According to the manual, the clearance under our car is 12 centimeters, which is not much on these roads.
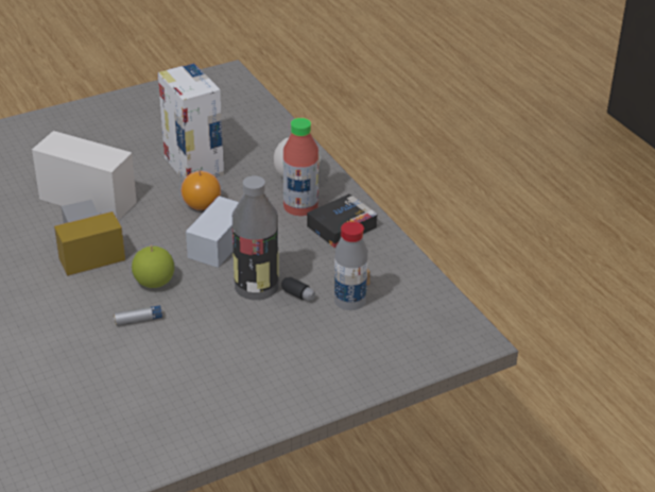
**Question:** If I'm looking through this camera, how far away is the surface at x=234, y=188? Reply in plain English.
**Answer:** Along the camera's viewing axis, the surface at x=234, y=188 is 203 centimeters out.

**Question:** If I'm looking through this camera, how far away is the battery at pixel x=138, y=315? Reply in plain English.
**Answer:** Relative to the camera, the battery at pixel x=138, y=315 sits at a depth of 176 centimeters.

